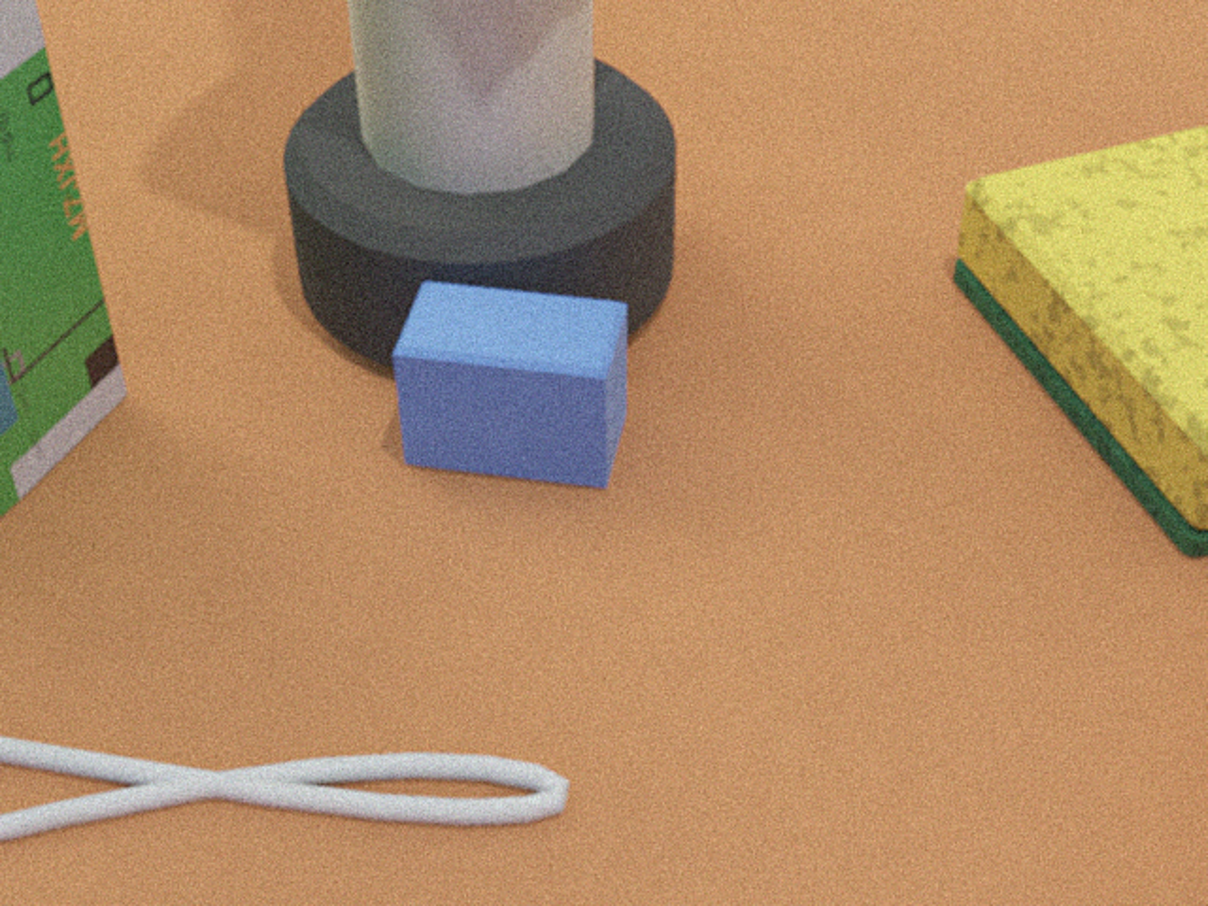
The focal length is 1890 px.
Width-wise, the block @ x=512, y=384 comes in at 4.1 centimeters.
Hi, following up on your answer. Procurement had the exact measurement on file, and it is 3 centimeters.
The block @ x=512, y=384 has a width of 3 centimeters.
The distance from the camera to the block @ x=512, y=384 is 23.4 centimeters.
